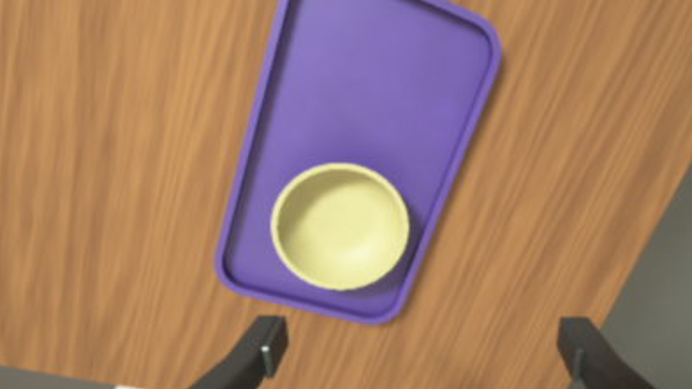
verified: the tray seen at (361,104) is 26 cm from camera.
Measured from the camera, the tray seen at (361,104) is 26 cm away.
